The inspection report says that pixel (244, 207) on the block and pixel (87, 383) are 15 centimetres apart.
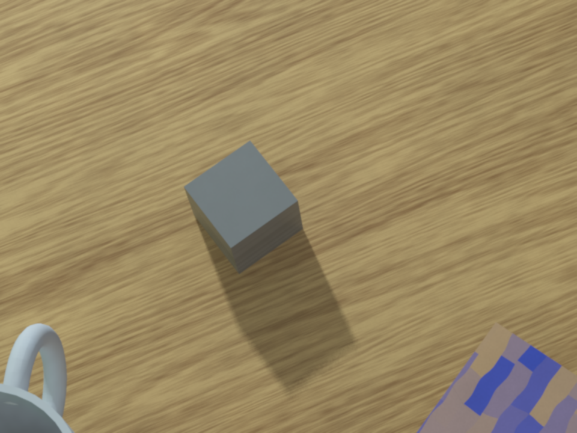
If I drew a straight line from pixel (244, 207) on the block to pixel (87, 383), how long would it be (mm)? 150 millimetres.
